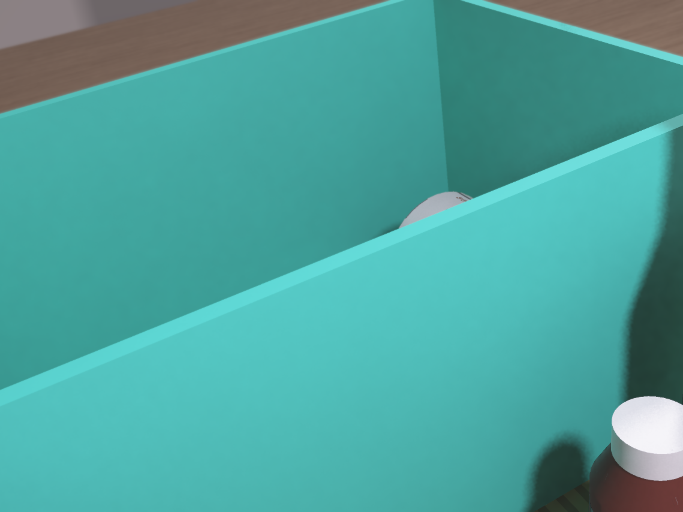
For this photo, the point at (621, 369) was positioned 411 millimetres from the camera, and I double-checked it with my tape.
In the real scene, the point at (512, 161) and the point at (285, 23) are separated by 3912 millimetres, point to point.
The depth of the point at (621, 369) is 411 millimetres.
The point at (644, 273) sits 390 millimetres from the camera.
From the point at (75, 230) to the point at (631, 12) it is 3677 millimetres.
